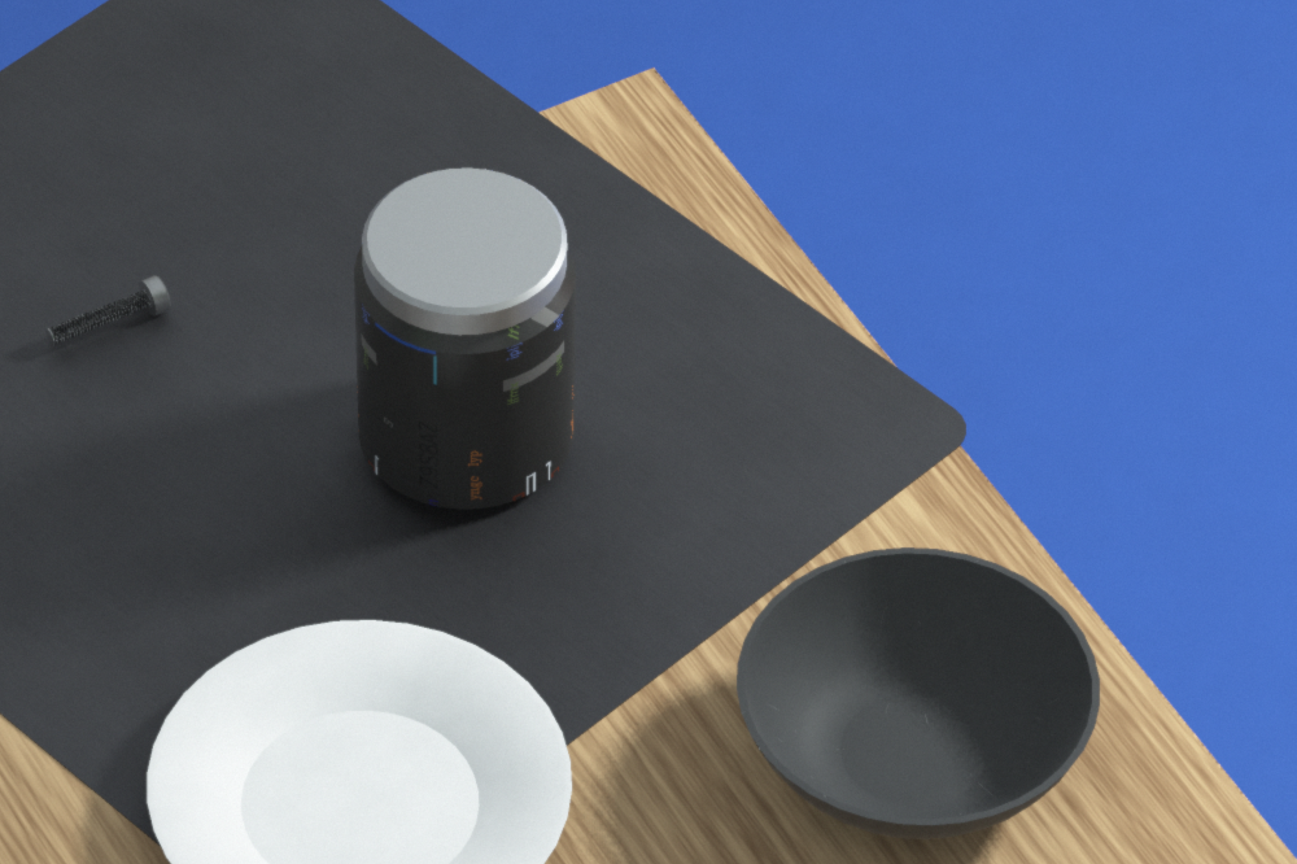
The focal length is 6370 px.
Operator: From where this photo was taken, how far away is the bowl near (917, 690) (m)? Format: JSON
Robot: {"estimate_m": 2.4}
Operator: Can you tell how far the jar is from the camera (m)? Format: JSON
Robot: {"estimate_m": 2.4}
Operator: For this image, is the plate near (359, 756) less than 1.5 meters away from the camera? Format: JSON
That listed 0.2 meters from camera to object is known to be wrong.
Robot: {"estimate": false}
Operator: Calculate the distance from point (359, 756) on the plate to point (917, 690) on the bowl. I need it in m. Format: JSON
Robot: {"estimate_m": 0.2}
